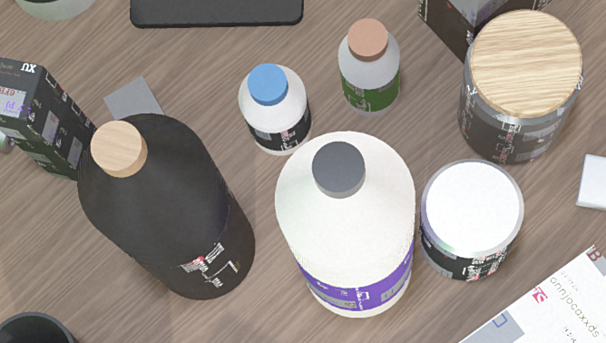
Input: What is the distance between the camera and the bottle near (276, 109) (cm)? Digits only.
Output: 90.7
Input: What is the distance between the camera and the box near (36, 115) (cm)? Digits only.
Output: 84
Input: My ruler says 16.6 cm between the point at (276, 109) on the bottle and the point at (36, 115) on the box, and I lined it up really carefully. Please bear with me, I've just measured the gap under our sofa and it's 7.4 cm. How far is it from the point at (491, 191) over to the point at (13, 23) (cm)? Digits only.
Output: 41.8
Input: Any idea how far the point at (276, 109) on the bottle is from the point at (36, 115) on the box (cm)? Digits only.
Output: 16.6
